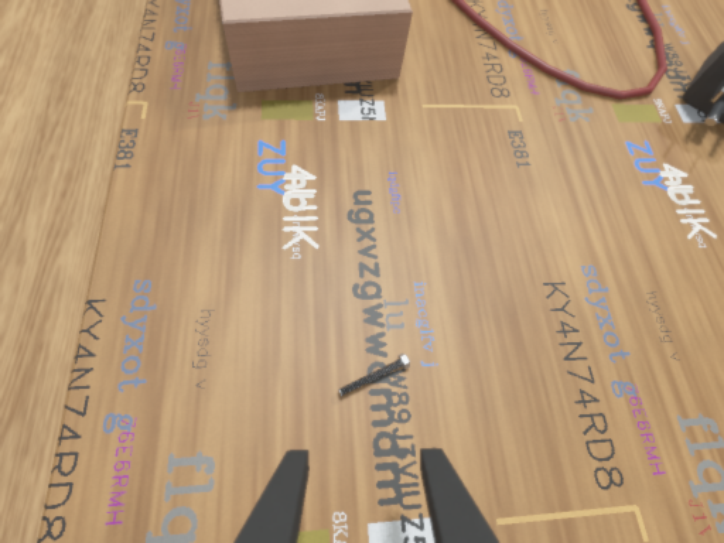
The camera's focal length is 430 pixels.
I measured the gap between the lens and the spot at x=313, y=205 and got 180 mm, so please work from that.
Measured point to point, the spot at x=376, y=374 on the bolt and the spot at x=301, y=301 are 39 mm apart.
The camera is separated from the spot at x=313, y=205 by 180 mm.
